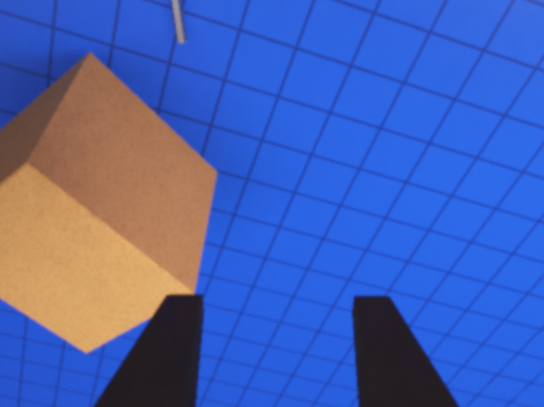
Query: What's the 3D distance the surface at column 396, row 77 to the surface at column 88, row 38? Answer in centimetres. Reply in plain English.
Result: My estimate is 13.3 cm.
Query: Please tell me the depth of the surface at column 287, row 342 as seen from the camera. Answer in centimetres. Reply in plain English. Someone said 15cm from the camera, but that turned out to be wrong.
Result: Around 40 cm.
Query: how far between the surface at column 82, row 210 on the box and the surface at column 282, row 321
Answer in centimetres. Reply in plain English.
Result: Somewhere around 19 cm.
